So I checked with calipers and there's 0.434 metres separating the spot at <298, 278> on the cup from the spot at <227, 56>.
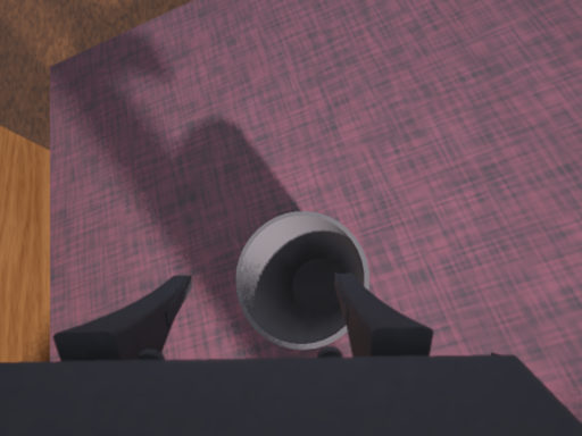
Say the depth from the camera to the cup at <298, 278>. It's 0.394 metres away.
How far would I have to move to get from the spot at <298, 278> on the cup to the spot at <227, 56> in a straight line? Straight line: 0.434 metres.
